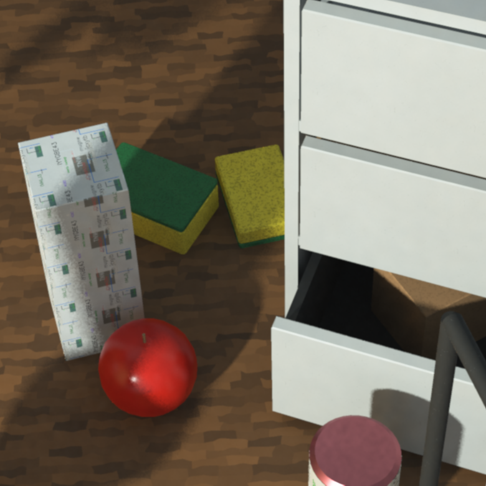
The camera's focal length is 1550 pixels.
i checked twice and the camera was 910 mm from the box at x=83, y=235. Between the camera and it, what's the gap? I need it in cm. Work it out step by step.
Distance from the camera ≈ 91.0 cm (given)
Answer: 91.0 cm
